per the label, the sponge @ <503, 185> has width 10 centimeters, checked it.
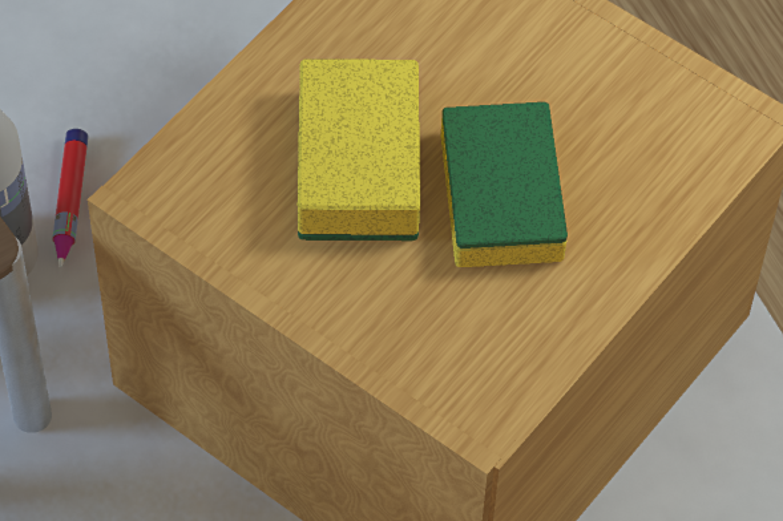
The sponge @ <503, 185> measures 10 centimeters across.
